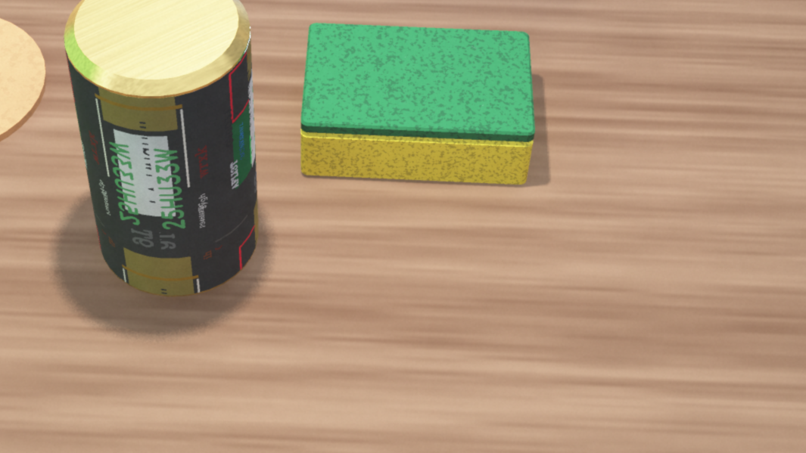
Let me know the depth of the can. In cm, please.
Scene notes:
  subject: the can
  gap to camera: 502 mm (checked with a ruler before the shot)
50.2

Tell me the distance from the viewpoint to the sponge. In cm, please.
60.7

